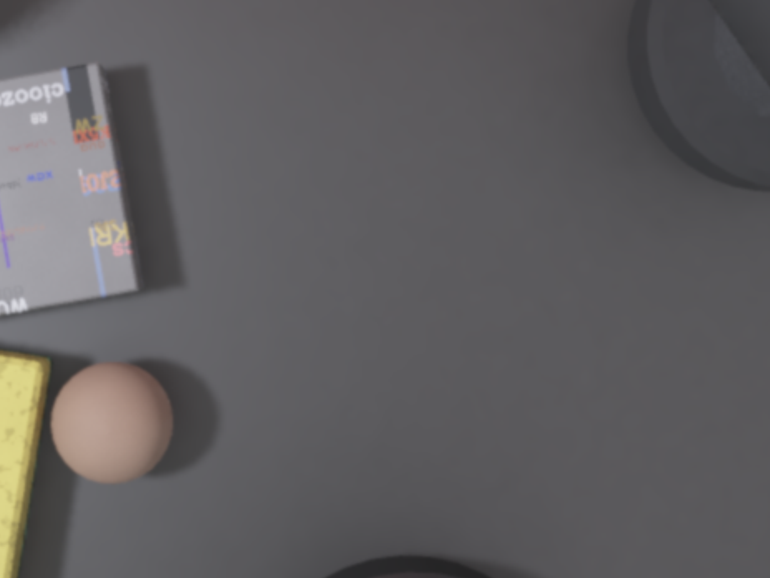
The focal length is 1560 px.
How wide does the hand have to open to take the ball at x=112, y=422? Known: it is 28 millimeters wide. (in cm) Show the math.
Actual size = 2.8 cm (your figure)
Answer: 2.8 cm
